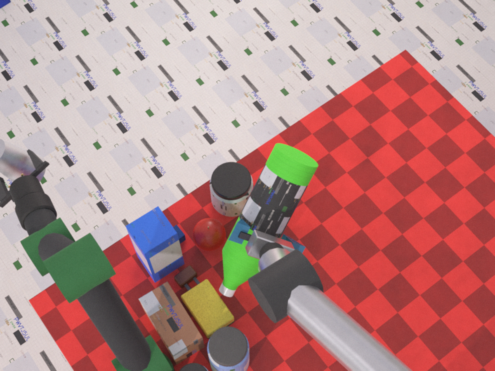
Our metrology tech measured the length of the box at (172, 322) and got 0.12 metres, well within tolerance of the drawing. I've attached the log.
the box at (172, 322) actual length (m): 0.12
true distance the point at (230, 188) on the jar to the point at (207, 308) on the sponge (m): 0.2
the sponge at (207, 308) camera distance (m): 1.2
